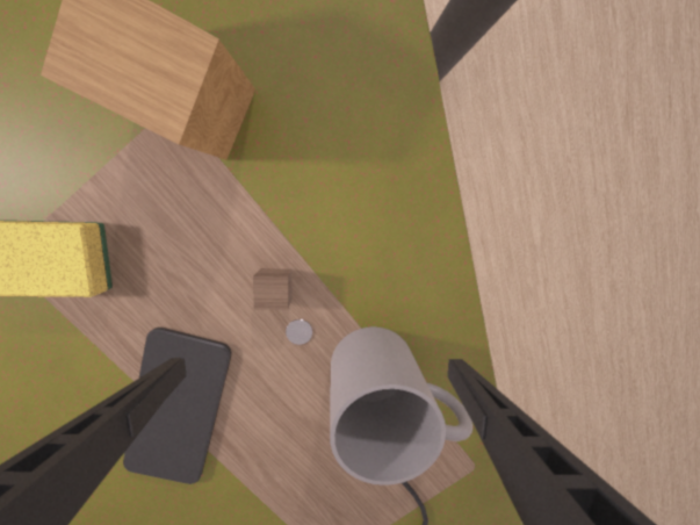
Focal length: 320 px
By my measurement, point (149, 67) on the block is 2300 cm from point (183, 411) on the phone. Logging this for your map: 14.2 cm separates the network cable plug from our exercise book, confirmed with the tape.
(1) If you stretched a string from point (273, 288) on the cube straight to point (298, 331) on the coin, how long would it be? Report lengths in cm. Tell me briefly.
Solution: Straight line: 5.8 cm.
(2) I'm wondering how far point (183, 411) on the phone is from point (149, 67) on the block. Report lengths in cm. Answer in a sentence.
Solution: It looks closer to 28.1 cm, so I'd double-check that 2300 cm.
